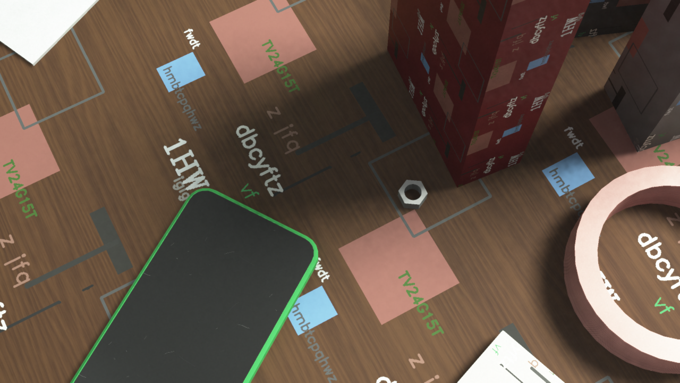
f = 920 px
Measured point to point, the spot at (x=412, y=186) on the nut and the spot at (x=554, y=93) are 0.095 m apart.
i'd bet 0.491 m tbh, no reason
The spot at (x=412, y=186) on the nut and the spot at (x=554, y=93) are 0.095 m apart.
